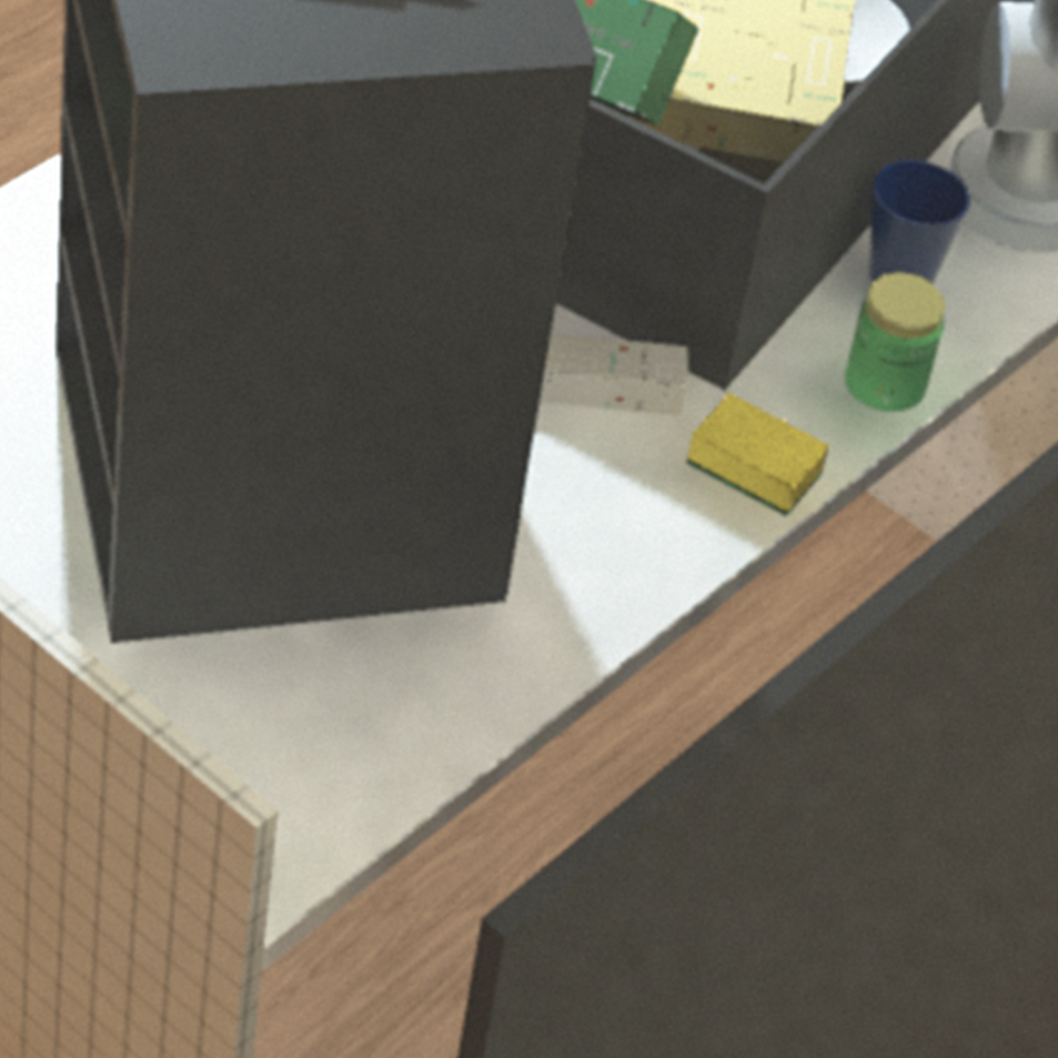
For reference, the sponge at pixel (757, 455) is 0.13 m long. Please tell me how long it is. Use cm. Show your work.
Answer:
Real span: about 13.0 cm (as stated)
No estimate is needed, so the answer is 13.0 cm.
